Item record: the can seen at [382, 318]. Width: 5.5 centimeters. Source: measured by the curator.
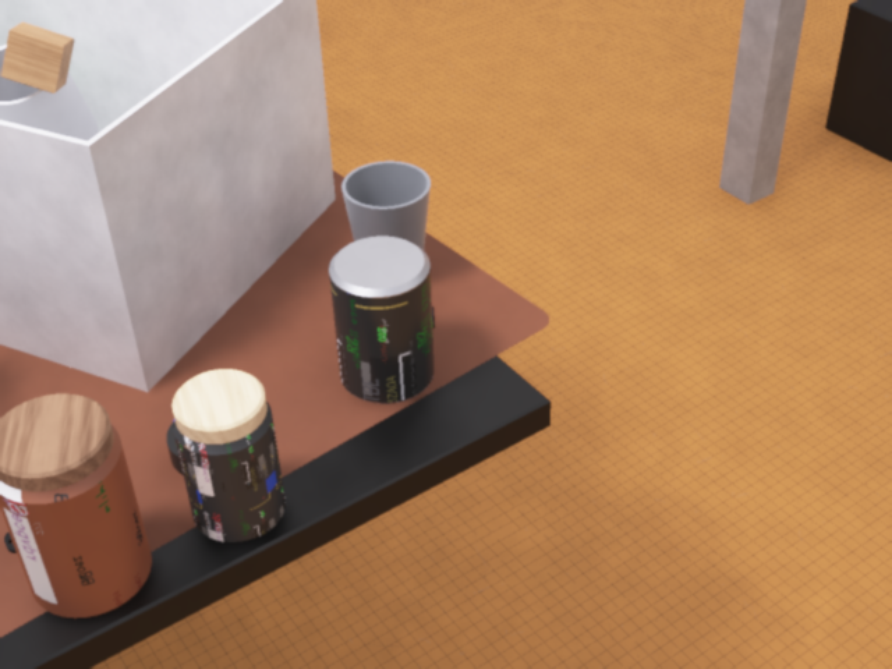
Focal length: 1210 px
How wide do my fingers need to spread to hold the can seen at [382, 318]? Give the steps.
True size ≈ 5.5 cm, as given
There's nothing to calculate: the width is 5.5 cm.
